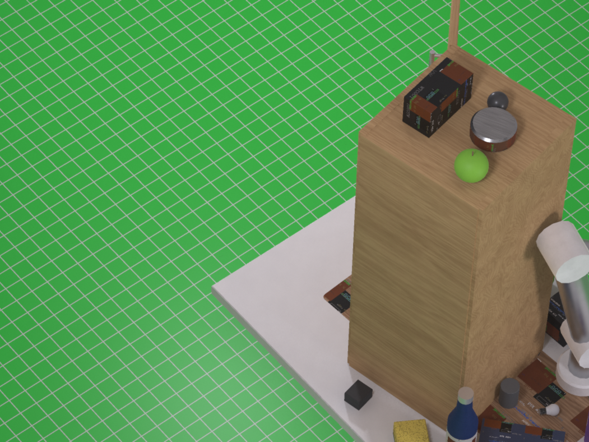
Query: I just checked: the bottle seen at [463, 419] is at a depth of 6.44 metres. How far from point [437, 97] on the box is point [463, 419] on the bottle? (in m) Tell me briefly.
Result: Straight line: 0.86 metres.
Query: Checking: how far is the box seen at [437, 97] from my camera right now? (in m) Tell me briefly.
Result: That's 6.04 metres.
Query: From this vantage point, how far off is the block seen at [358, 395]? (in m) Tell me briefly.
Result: It's 6.69 metres away.
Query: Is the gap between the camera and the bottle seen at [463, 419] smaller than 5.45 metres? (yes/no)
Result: no
